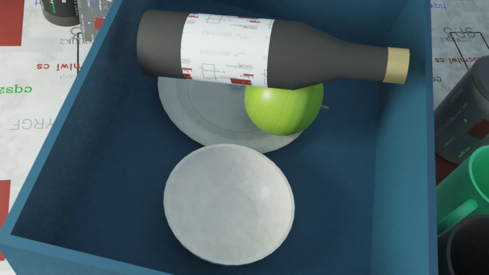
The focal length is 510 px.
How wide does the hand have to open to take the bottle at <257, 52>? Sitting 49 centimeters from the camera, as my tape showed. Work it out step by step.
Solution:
Distance from the camera ≈ 49.0 cm (your figure)
Endpoints: (269, 87), (275, 20)
Size in the image = √((275 − 269)² + (87 − 20)²) = 67 px
Physical size = distance from the camera × size in the image ÷ focal length = 49.0 × 67 ÷ 510 = 6.4 cm
